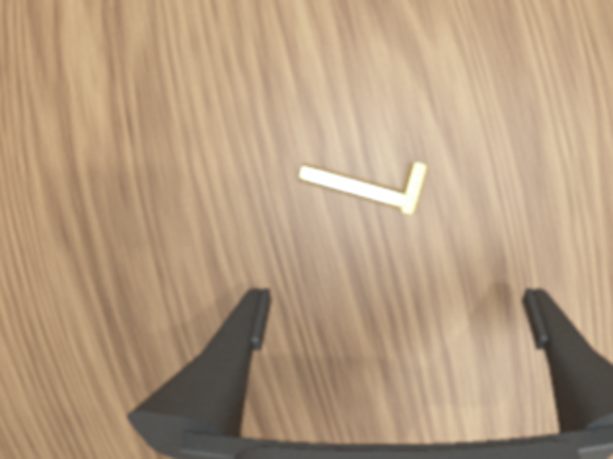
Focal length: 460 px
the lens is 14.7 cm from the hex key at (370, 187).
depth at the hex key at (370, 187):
14.7 cm
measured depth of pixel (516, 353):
15.5 cm
